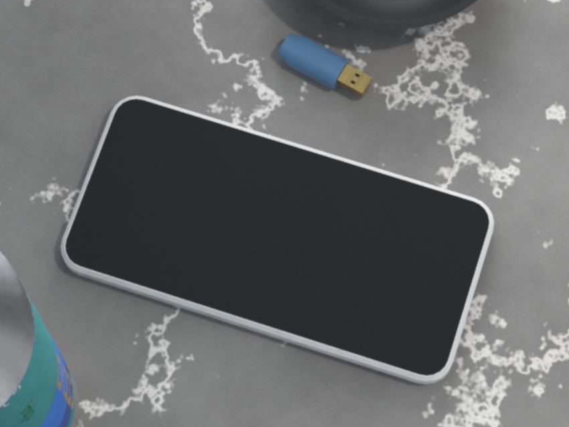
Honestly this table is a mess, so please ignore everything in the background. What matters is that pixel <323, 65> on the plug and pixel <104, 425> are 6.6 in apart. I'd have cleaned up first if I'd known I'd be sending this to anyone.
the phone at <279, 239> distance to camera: 26.4 in
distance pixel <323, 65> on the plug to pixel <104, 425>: 6.6 in
